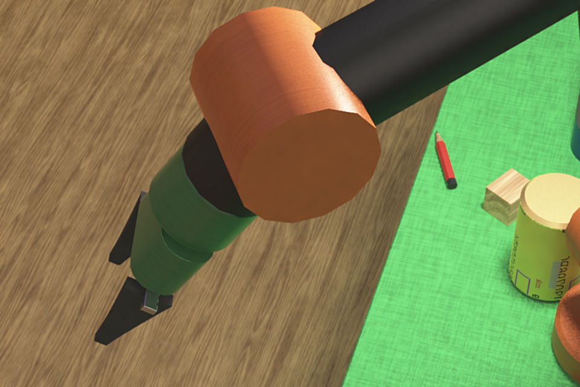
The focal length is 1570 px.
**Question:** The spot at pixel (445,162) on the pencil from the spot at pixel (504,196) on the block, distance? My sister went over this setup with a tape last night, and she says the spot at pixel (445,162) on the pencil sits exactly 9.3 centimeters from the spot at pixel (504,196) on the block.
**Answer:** 9.3 centimeters.

